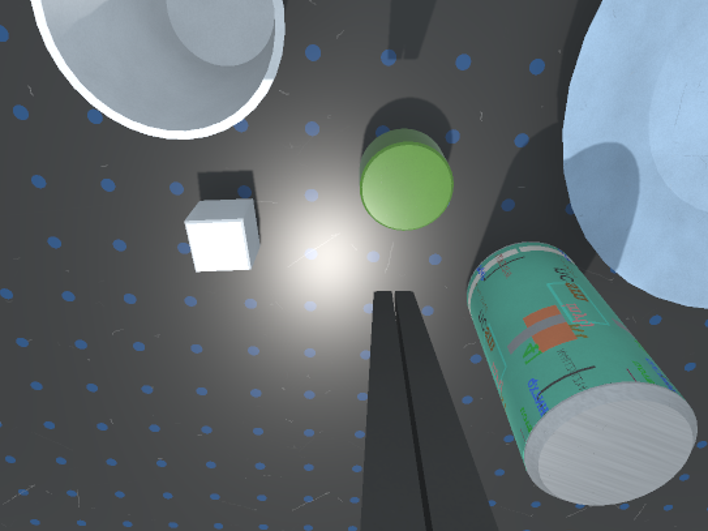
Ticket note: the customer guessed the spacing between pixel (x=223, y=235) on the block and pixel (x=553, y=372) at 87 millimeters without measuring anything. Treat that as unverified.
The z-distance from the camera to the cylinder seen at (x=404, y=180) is 233 millimeters.
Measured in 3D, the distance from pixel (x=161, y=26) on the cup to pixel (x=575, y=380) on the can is 225 millimeters.
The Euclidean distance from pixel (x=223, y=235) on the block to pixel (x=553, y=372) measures 163 millimeters.
